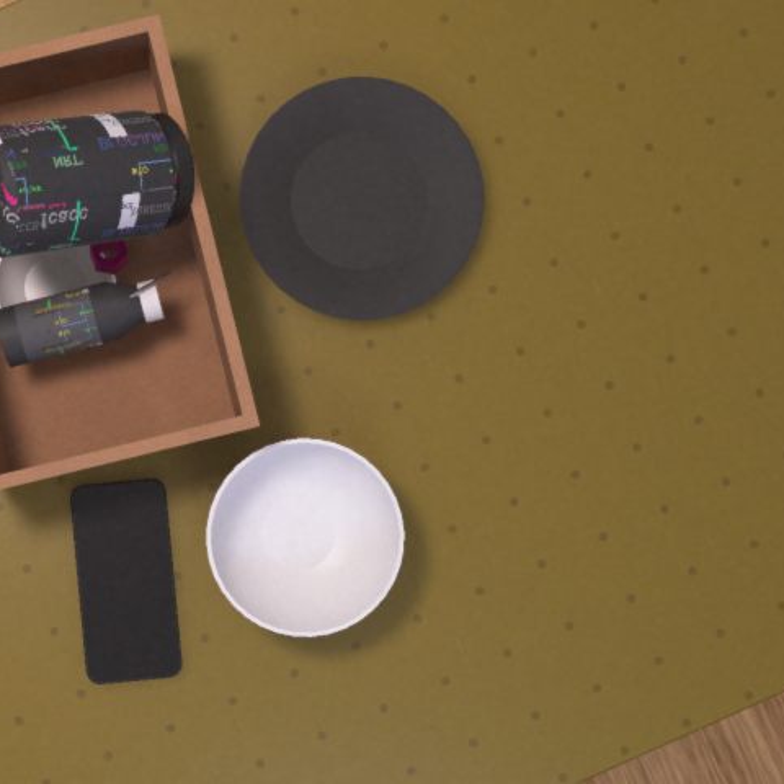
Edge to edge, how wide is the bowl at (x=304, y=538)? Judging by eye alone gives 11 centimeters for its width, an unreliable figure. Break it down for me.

Distance ≈ 122.4 cm
Edges: (208, 538), (402, 538)
Apparent span = 402 - 208 = 194 px
Focal length ≈ 1640 px
True span = distance × apparent span / focal length = 122.4 × 194 / 1640 = 14.5 cm
